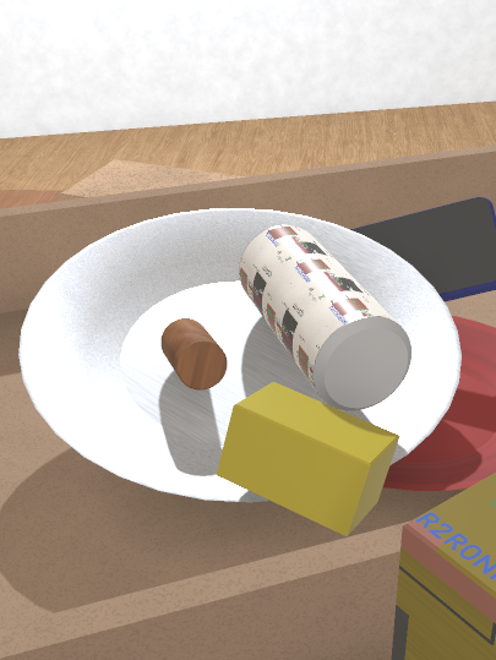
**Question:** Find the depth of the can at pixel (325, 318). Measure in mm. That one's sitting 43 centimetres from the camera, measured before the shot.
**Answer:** 430 millimeters

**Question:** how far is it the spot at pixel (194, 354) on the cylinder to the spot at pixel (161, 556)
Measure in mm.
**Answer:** 105 millimeters

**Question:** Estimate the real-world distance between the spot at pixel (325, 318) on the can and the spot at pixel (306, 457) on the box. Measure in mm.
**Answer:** 82 millimeters

